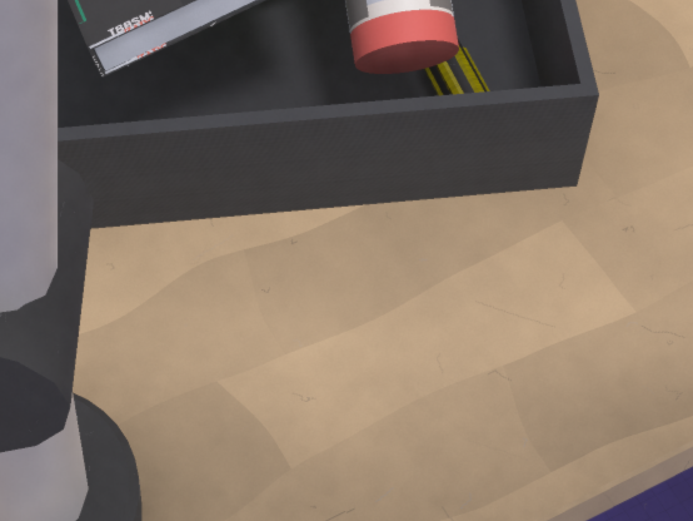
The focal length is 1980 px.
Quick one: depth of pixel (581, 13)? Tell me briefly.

Pixel (581, 13) is at a depth of 103.6 cm.

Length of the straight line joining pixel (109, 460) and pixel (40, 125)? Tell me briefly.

The 3D distance between pixel (109, 460) and pixel (40, 125) comes to 28.7 cm.

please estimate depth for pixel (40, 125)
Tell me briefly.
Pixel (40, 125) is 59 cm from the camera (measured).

The range from the camera to pixel (40, 125) is 59 cm.

